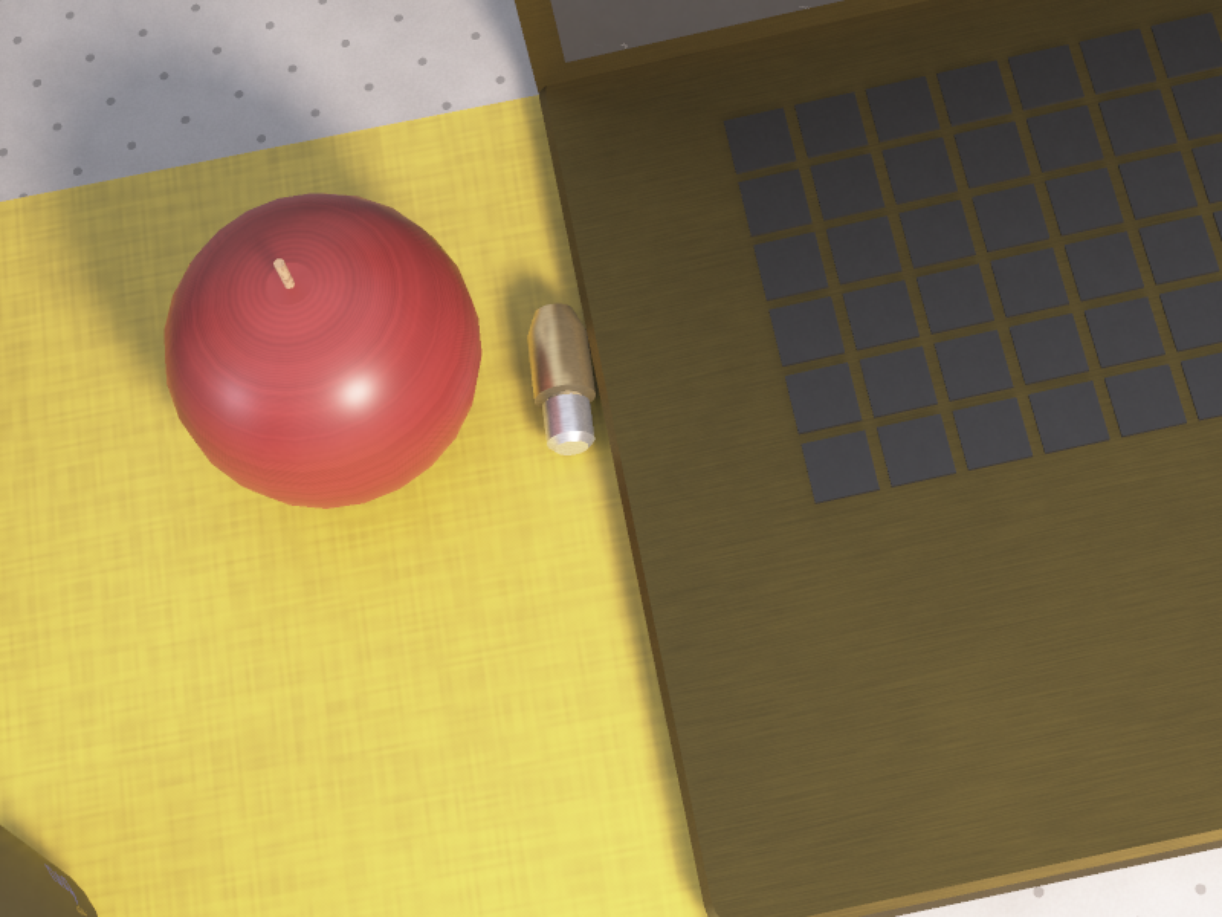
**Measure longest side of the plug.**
about 1.6 inches

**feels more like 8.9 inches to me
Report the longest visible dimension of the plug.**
about 1.6 inches

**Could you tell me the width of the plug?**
about 0.6 inches

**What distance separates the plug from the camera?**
about 23.9 inches

